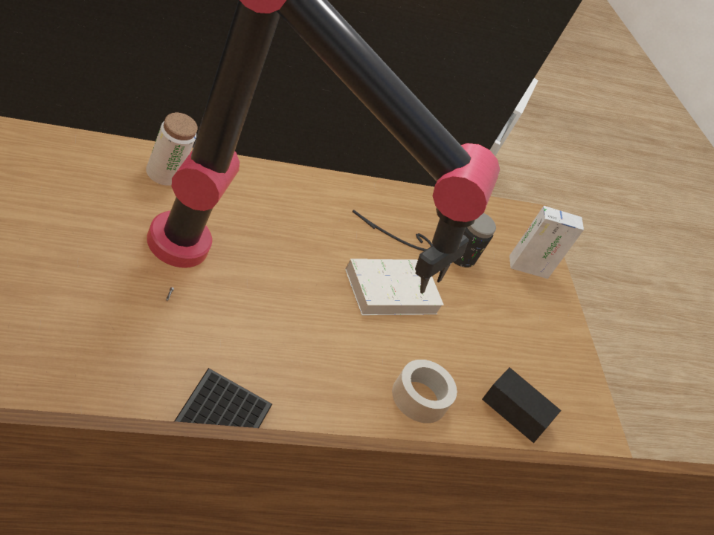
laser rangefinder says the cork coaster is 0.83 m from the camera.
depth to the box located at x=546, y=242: 2.7 m
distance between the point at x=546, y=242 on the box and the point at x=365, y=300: 0.4 m
